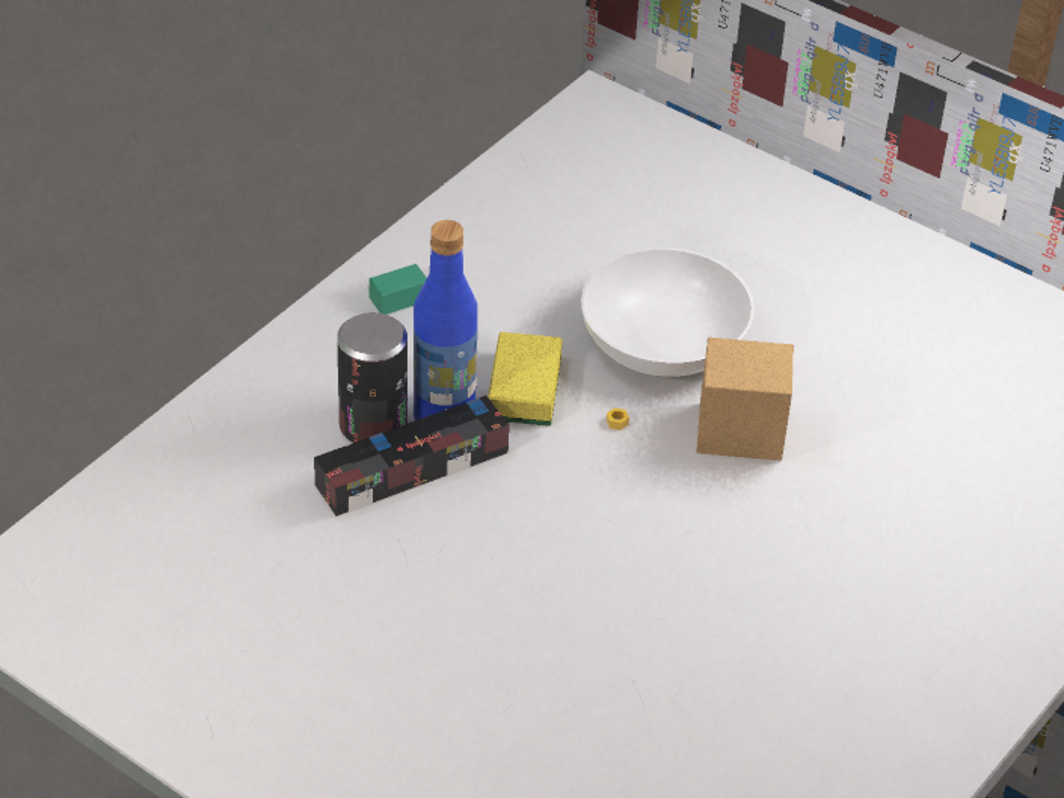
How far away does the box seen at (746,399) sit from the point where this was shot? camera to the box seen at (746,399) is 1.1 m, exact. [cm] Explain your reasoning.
Distance from the camera ≈ 110.0 cm (your figure)
No estimate is needed, so the answer is 110.0 cm.
